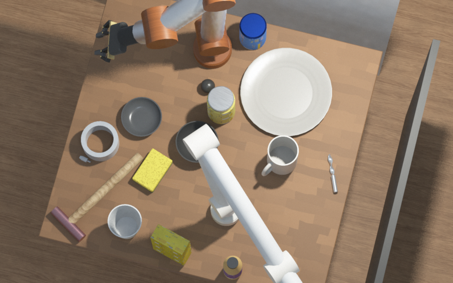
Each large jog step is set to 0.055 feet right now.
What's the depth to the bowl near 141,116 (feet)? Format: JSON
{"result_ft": 16}
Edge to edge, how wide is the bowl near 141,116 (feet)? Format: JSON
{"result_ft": 0.4}
